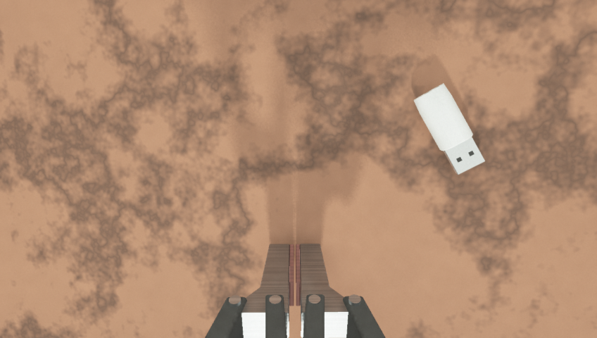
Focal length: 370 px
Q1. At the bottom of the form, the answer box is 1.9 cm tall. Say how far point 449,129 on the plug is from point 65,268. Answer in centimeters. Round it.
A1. 21 cm

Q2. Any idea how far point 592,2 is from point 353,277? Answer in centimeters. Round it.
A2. 15 cm

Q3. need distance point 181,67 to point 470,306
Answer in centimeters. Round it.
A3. 18 cm

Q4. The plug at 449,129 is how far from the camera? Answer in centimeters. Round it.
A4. 15 cm

